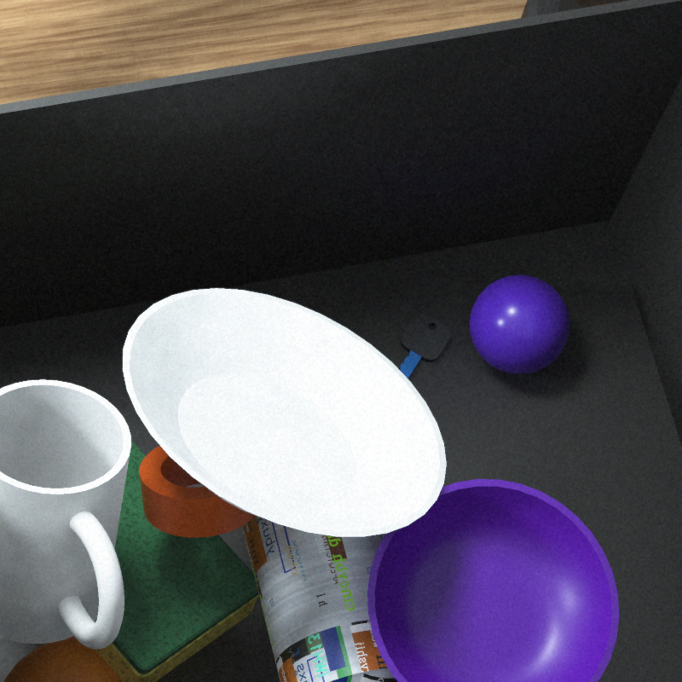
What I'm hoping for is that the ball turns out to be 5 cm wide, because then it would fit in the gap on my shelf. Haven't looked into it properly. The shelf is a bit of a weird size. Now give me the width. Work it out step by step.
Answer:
Distance: about 116.3 cm
Edges: (484, 359), (554, 289)
Apparent span = sqrt((554 - 484)^2 + (359 - 289)^2) = 99 px
Focal length: about 2450 px
Real span = distance * apparent span / focal length = 116.3 * 99 / 2450 = 4.7 cm
